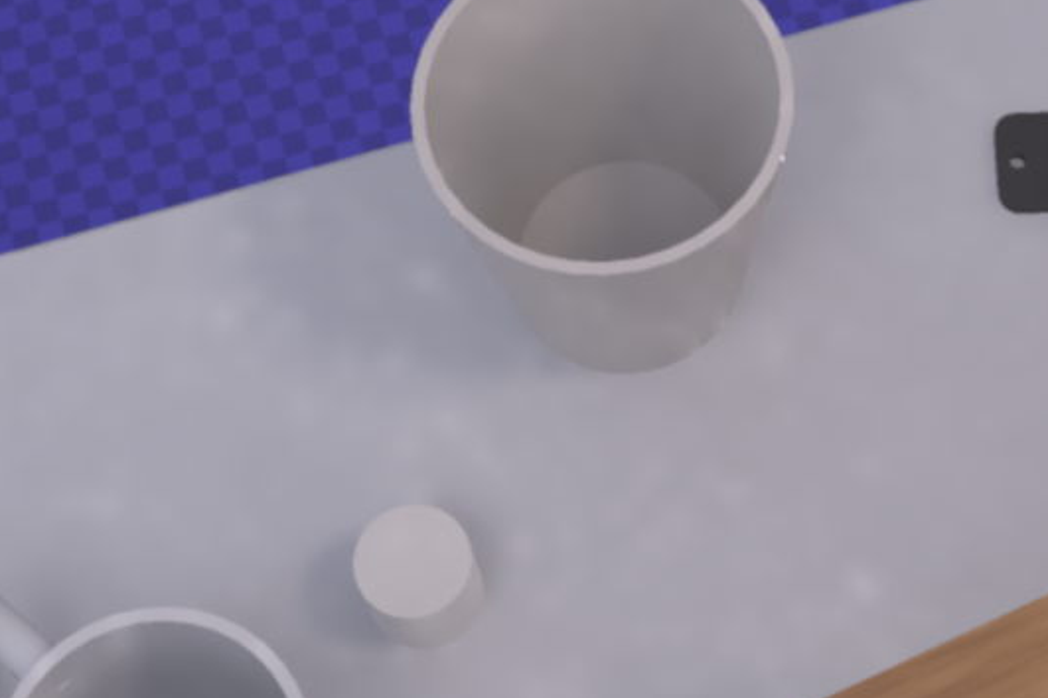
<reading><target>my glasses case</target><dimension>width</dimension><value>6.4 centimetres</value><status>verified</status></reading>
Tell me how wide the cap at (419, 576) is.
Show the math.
Depth ≈ 64.7 cm
Edges: (368, 602), (470, 551)
Span in the image = √((470 - 368)² + (602 - 551)²) = 114 px
Focal length ≈ 2750 px
True span = depth × span in the image / focal length = 64.7 × 114 / 2750 = 2.7 cm
